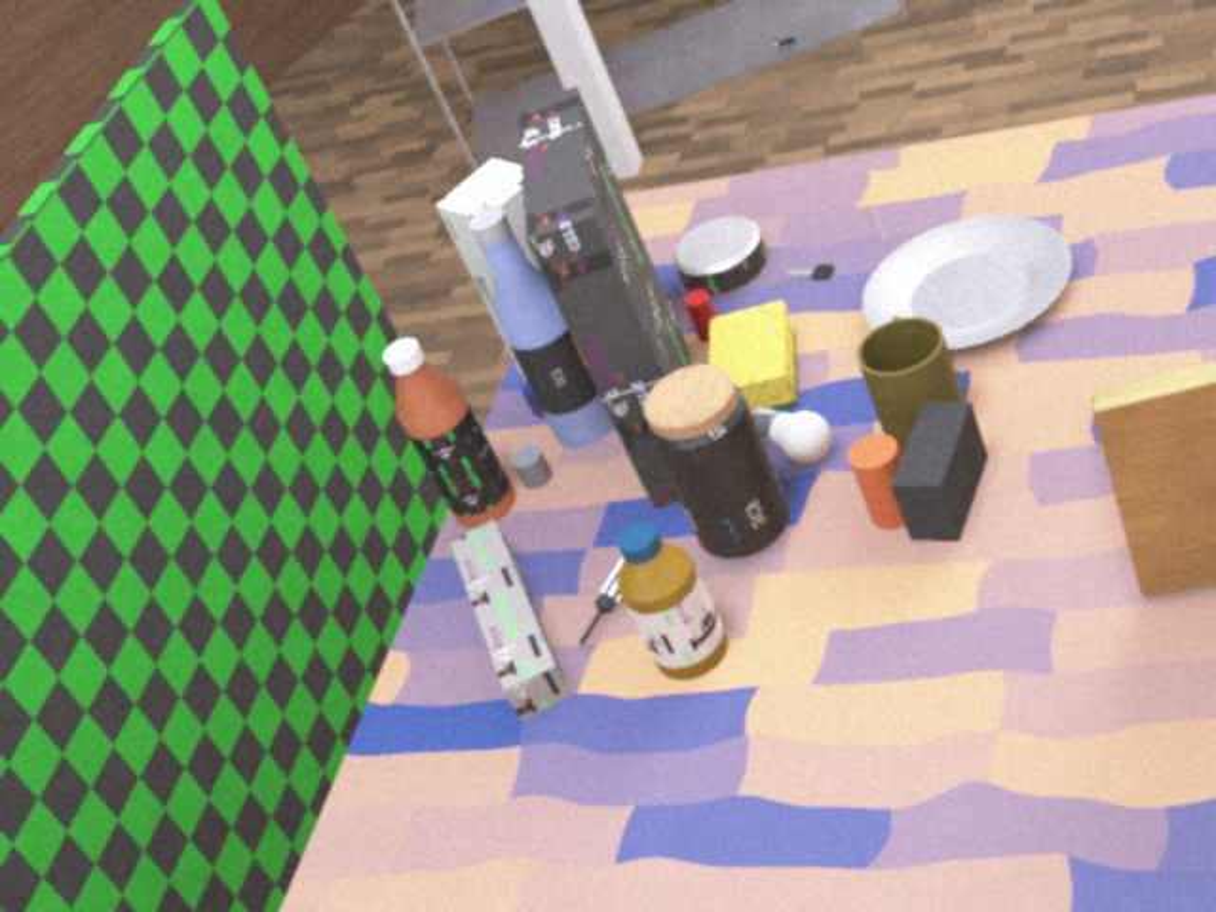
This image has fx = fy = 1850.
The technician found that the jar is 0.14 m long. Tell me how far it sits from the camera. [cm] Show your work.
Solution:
Physical size = 14.0 cm (your figure)
Edges: (676, 371), (759, 551)
Size in pixels = √((759 − 676)² + (551 − 371)²) = 198 px
Depth = focal length × physical size ÷ size in pixels = 1850 × 14.0 ÷ 198 = 130.8 cm
